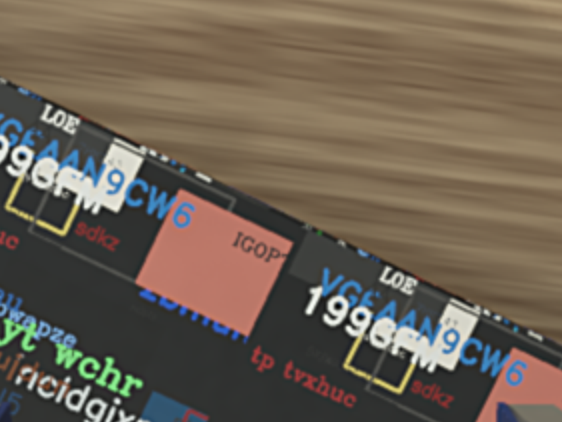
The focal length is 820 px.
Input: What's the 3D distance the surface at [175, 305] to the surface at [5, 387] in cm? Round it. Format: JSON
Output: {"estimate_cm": 4}
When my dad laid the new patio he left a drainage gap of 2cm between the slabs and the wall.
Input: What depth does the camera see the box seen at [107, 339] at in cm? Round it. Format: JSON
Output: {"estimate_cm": 19}
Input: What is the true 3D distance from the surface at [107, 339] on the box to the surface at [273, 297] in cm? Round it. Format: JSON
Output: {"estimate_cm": 4}
